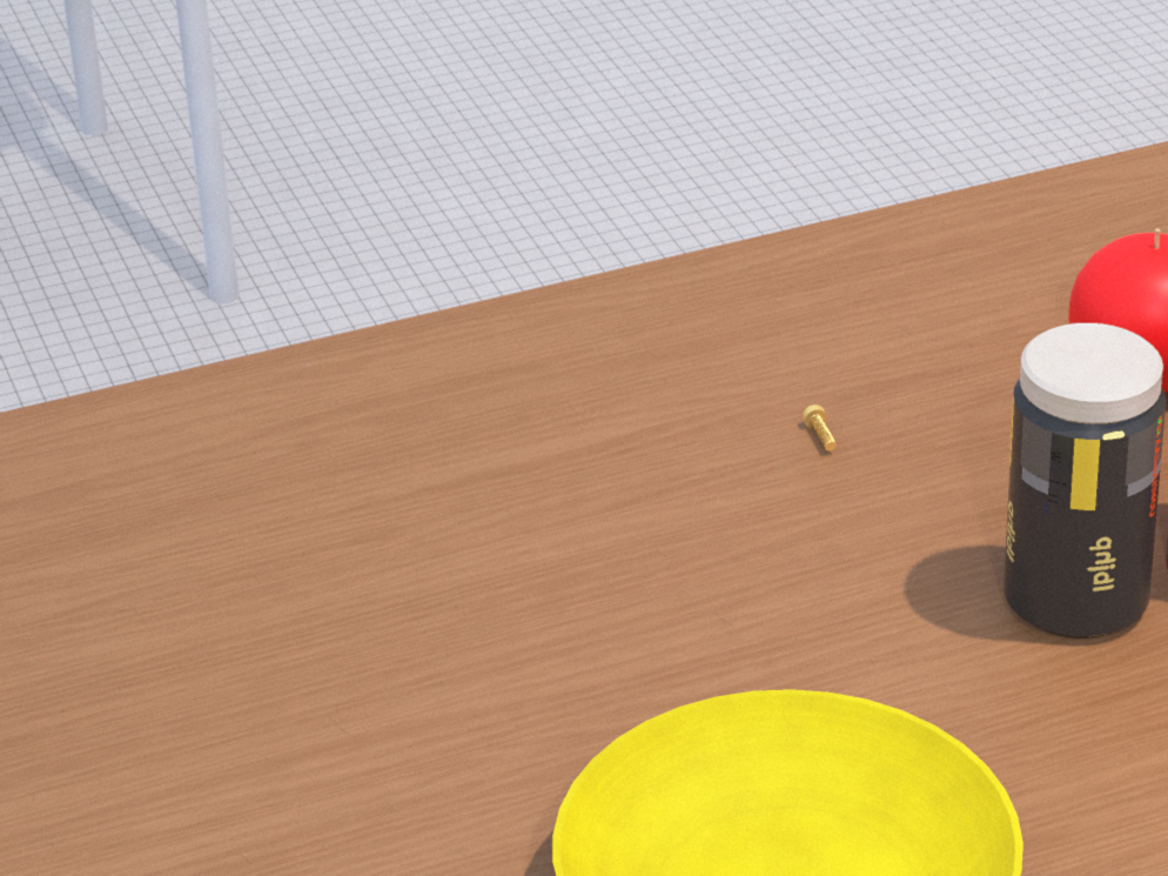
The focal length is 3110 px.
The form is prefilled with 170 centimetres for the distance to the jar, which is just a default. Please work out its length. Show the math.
Distance ≈ 138.3 cm
Endpoints: (1075, 638), (1093, 323)
Size in pixels = √((1093 − 1075)² + (638 − 323)²) = 316 px
Physical size = distance × size in pixels ÷ focal length = 138.3 × 316 ÷ 3110 = 14.1 cm
